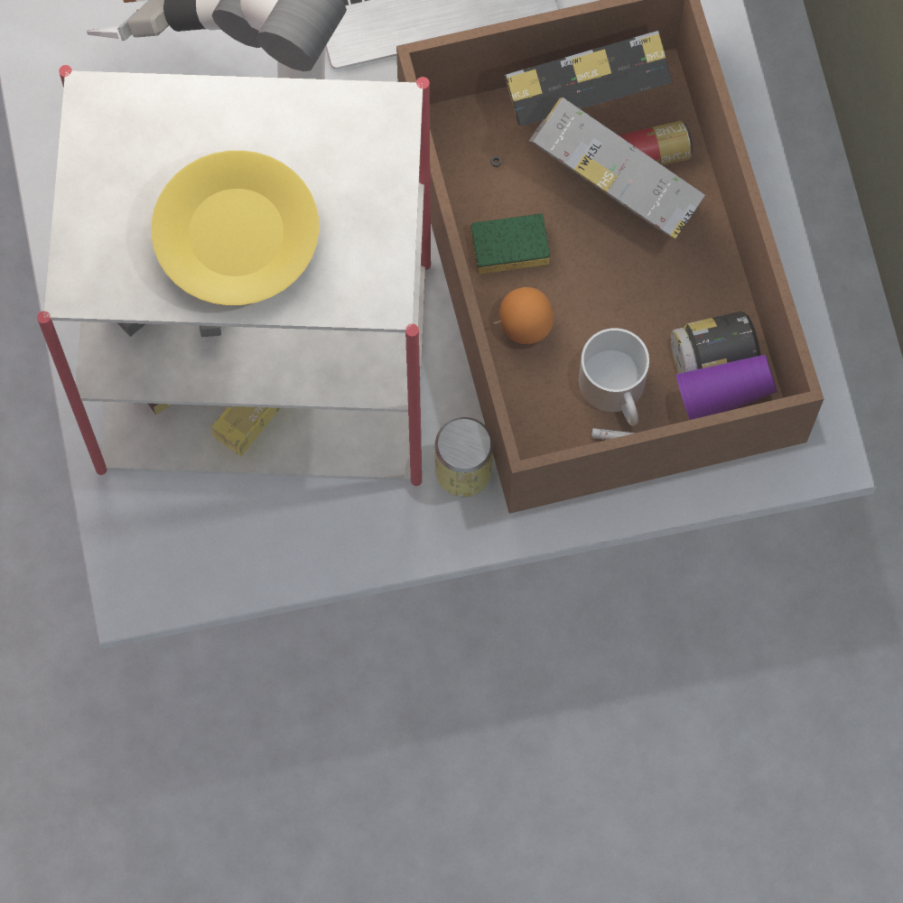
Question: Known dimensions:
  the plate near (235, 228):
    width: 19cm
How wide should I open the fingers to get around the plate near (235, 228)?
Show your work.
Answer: True size ≈ 19.0 cm, as given
No estimate is needed, so the answer is 19.0 cm.
